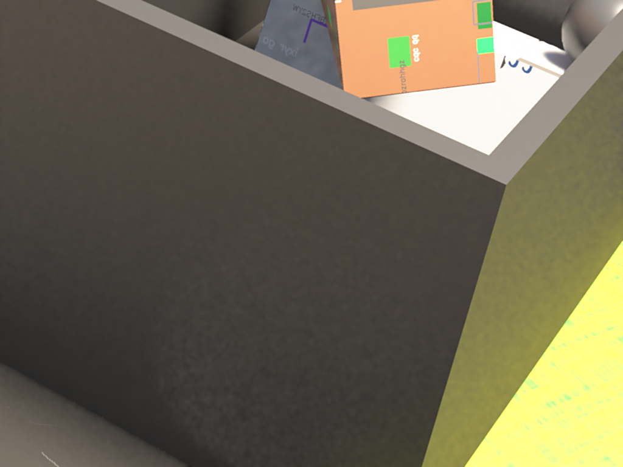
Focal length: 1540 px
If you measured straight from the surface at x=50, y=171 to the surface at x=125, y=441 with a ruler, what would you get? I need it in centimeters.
approximately 14.1 centimetres

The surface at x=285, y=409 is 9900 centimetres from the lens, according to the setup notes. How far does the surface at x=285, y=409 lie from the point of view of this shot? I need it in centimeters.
It looks closer to 66.8 centimetres, so I'd double-check that 9900 centimetres.

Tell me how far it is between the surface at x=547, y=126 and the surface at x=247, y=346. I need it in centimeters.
approximately 16.5 centimetres

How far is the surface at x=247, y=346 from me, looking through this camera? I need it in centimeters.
approximately 66.1 centimetres

